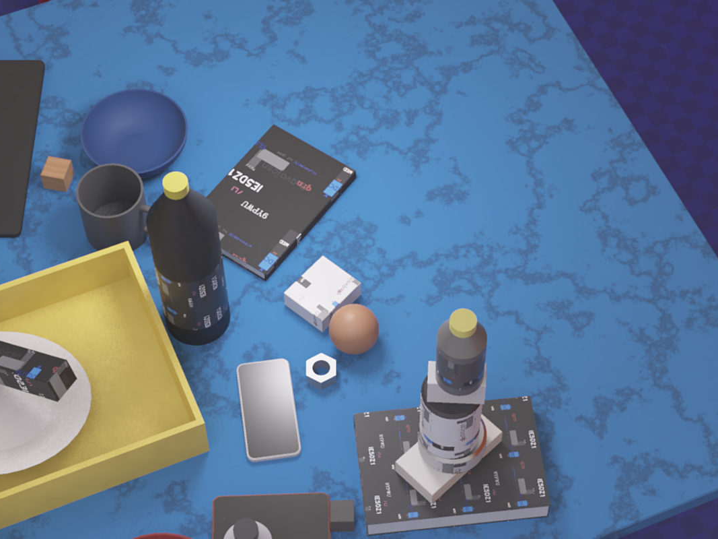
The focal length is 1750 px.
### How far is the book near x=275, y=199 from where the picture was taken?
246 cm

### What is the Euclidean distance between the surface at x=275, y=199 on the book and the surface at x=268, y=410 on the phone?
33 cm

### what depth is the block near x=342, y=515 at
218 cm

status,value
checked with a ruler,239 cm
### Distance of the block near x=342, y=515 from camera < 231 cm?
Nope

